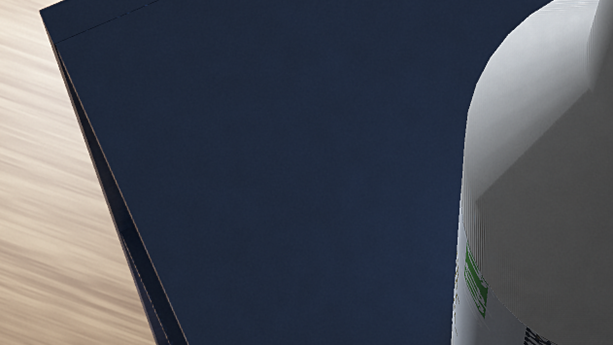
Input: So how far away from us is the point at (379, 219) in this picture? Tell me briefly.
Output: About 756 mm.
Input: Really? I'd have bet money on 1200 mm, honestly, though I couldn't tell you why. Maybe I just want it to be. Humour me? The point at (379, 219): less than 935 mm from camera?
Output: Yes
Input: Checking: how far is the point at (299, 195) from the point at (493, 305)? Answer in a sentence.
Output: My estimate is 164 mm.
